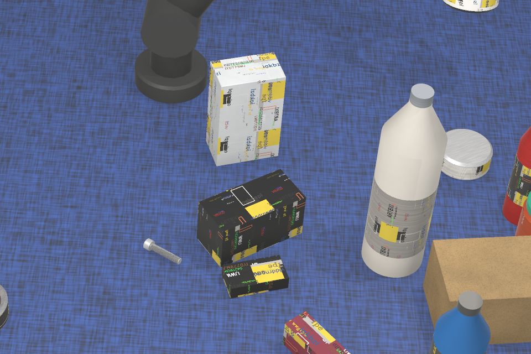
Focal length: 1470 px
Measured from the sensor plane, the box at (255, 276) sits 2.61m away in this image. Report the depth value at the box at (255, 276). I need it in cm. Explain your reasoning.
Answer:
Distance from the camera = 261.0 cm (as stated)
So the depth is 261.0 cm.
